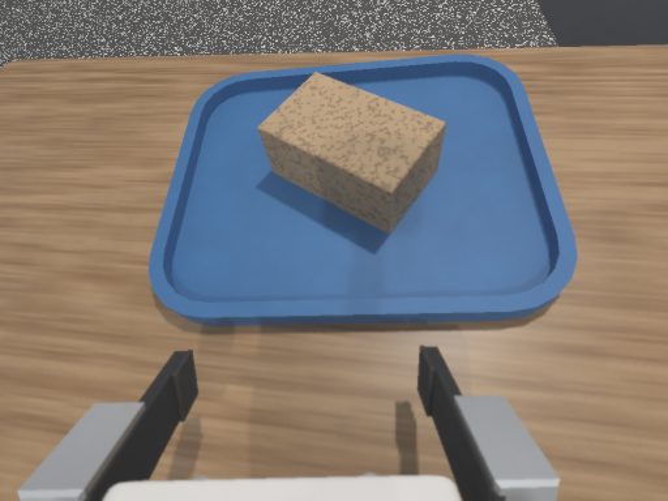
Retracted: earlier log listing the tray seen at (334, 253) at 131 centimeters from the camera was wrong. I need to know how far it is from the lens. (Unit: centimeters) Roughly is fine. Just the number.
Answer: 21
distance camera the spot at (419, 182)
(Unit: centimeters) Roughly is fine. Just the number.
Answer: 21
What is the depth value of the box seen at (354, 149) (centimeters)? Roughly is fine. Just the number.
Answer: 19
